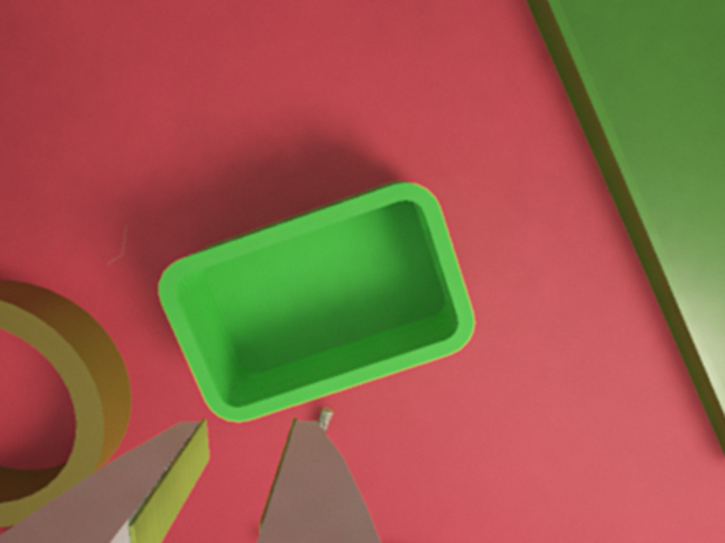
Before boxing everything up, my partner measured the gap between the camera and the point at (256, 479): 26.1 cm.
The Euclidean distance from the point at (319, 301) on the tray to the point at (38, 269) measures 12.9 cm.
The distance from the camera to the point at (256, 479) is 26.1 cm.
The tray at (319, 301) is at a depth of 23.9 cm.
